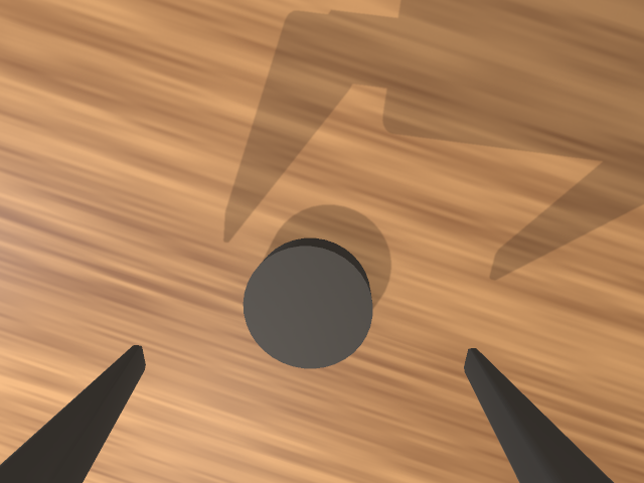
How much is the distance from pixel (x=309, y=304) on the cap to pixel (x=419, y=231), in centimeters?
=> Approximately 5.2 cm.
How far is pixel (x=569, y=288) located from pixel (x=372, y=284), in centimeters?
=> Approximately 7.8 cm.
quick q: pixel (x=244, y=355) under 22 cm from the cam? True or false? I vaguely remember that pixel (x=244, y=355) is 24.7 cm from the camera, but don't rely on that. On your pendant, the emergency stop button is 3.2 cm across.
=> True.
